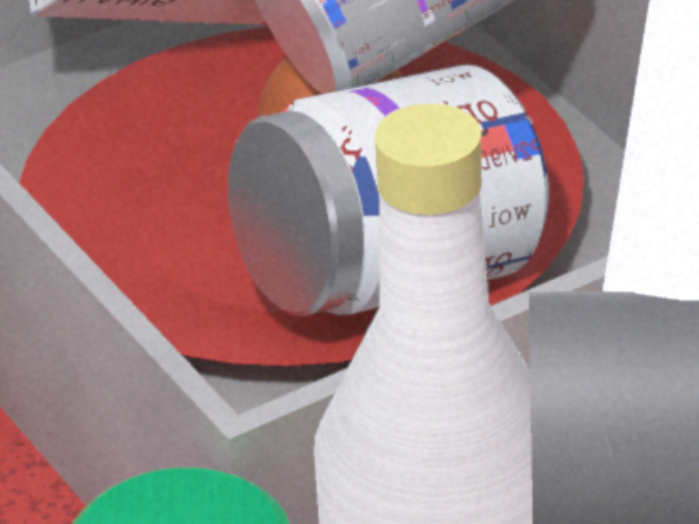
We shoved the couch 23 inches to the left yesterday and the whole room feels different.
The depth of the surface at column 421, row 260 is 40.2 inches.
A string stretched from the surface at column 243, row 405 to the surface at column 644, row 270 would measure 27.9 inches.
